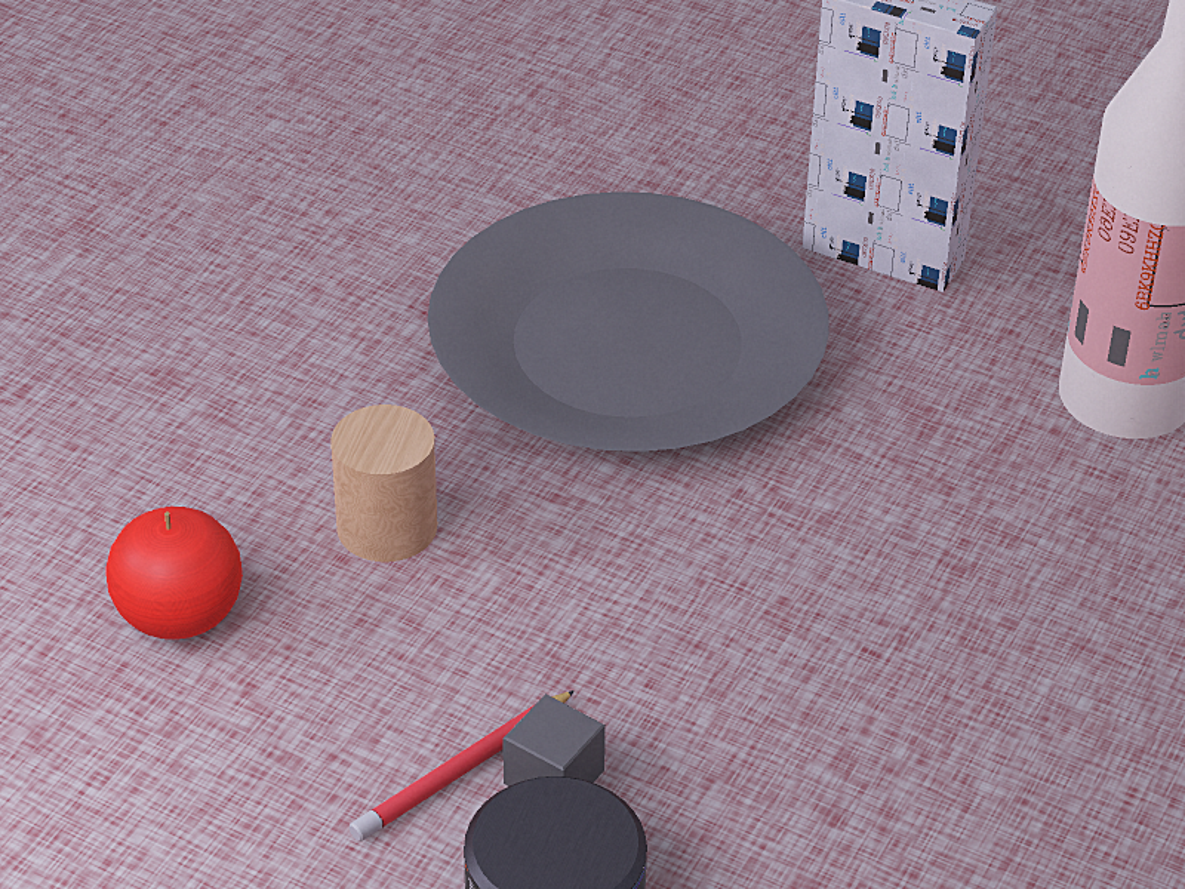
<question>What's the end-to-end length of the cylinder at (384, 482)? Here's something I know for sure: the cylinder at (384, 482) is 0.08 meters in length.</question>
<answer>0.08 meters</answer>
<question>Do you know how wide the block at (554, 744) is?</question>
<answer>around 0.05 meters</answer>
